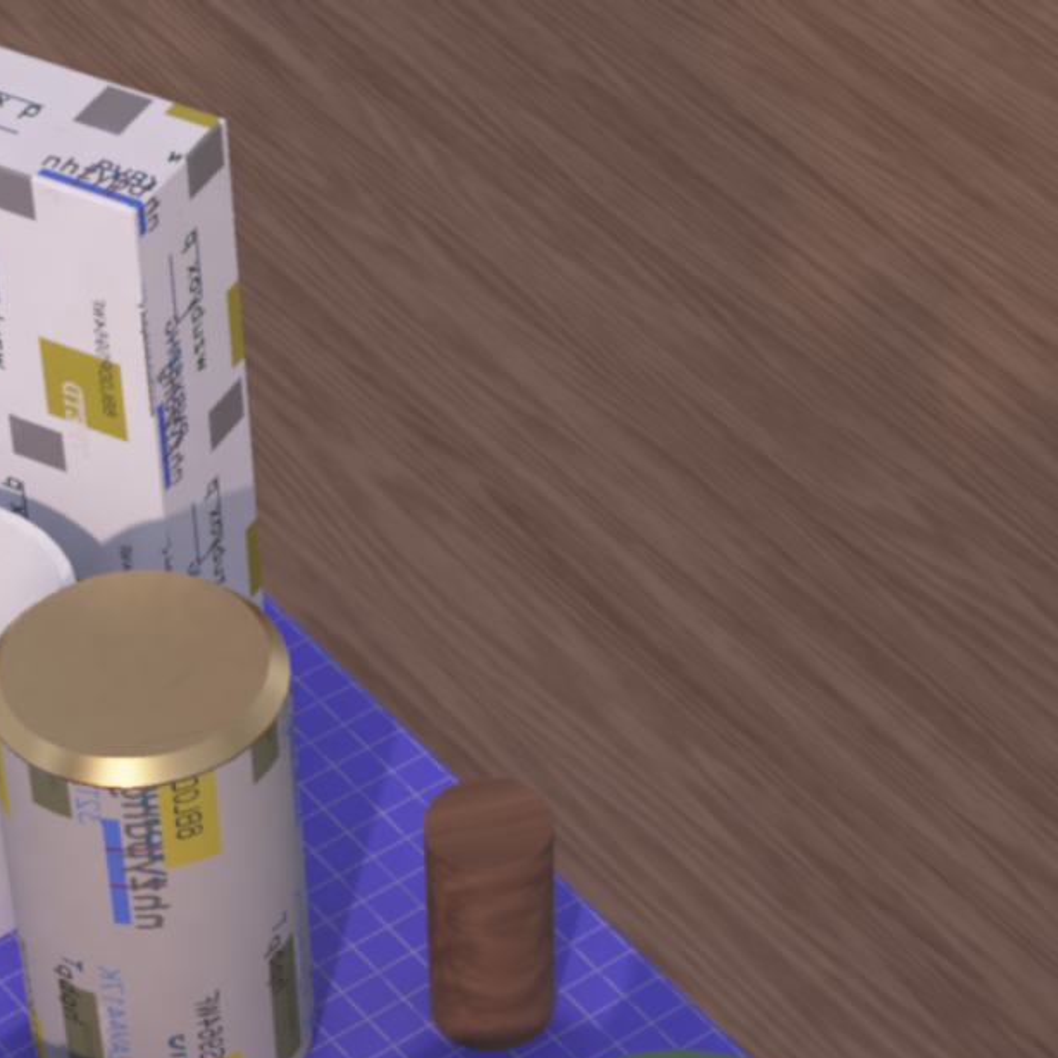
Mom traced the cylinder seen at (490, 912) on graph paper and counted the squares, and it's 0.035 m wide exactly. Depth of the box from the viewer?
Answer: 1.077 m
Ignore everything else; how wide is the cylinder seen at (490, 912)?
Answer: 0.035 m
